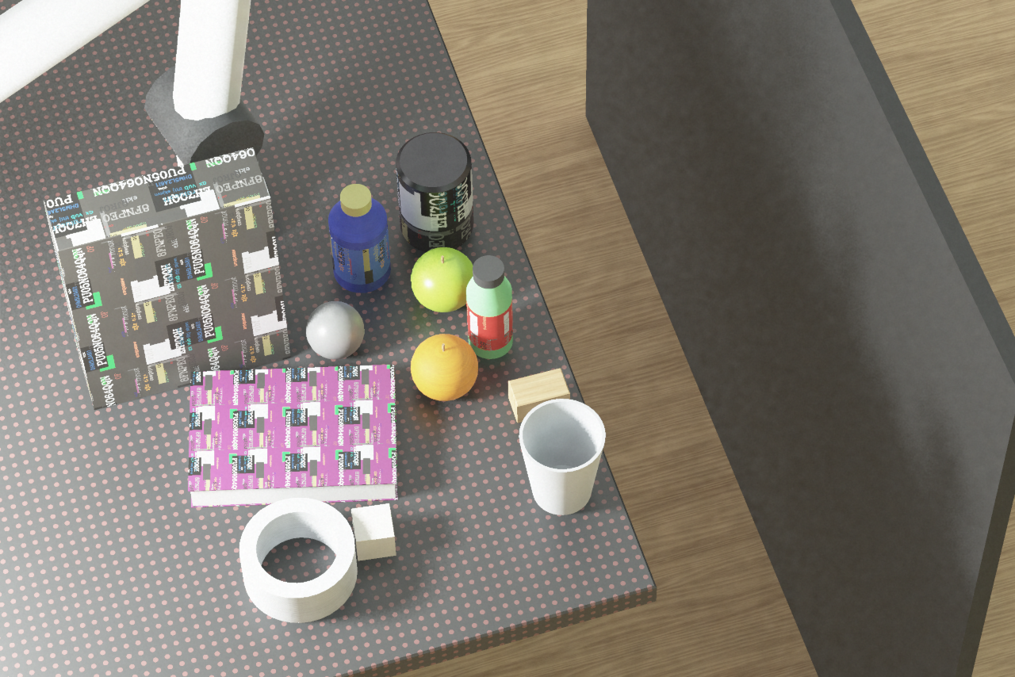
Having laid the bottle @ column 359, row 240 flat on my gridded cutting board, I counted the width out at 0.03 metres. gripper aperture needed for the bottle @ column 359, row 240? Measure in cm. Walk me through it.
Physical size = 3.0 cm (from the question)
So the width is 3.0 cm.
